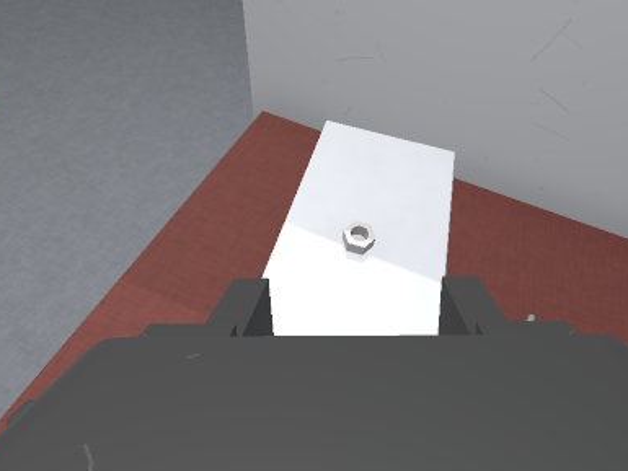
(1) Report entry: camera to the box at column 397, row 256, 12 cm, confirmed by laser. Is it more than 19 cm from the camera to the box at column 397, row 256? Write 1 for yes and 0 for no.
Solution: 0
